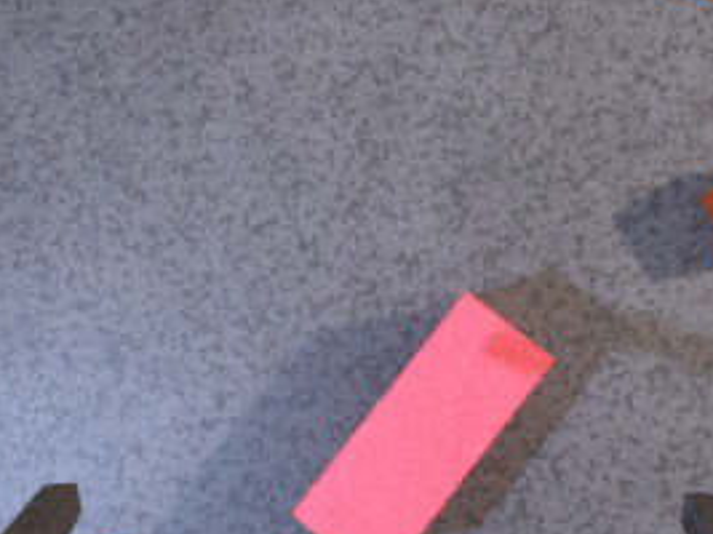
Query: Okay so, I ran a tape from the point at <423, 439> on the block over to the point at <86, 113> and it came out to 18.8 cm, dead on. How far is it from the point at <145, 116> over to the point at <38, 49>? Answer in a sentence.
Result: The vector from the point at <145, 116> to the point at <38, 49> has a length of 5.5 cm.
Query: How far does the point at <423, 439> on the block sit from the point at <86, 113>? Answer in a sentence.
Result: Taking depth into account, the point at <423, 439> on the block and the point at <86, 113> are 18.8 cm apart.
